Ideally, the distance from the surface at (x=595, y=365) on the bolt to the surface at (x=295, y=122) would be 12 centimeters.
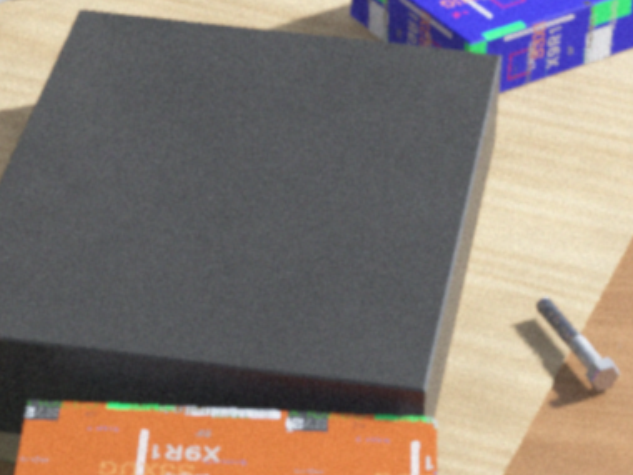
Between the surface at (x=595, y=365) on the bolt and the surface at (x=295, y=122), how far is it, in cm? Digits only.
13.7
